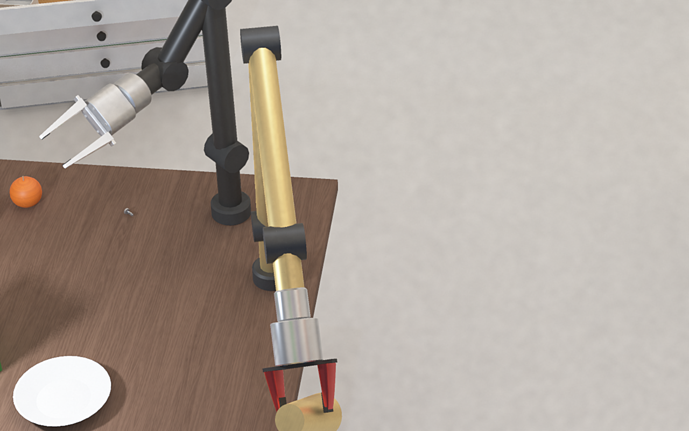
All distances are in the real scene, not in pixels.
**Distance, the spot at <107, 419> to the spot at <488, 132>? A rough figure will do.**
6 ft.

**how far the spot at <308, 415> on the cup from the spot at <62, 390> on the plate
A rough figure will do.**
2 ft.

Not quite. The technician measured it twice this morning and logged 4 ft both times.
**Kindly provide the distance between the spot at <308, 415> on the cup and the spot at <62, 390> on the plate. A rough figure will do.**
4 ft.

